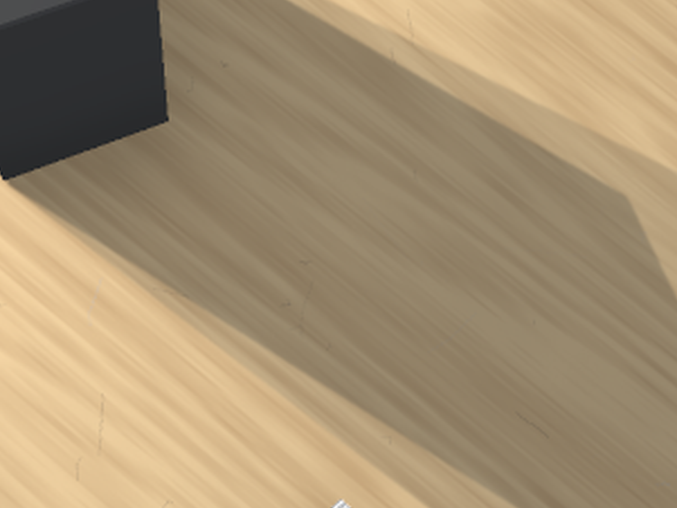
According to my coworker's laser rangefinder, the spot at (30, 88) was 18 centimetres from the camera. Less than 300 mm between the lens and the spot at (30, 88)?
Yes.
